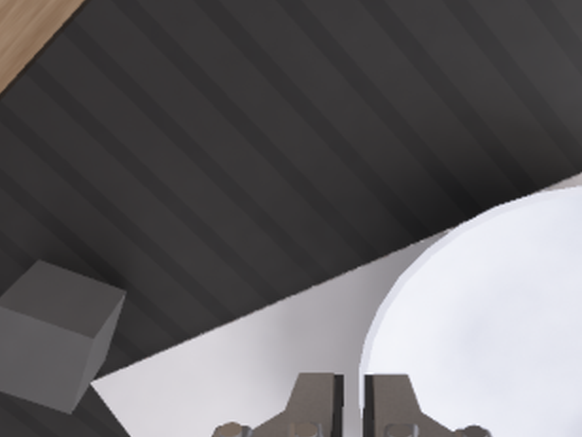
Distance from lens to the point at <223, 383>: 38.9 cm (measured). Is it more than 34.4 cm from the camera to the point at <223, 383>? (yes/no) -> yes
